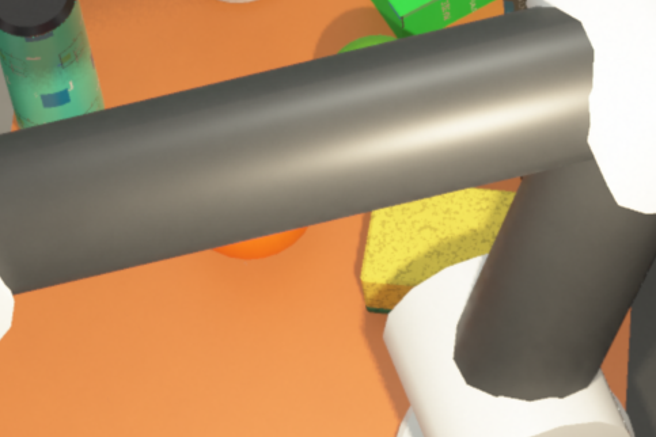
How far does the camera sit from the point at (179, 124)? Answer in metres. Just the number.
2.2

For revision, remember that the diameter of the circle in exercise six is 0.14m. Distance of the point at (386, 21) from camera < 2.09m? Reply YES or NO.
NO

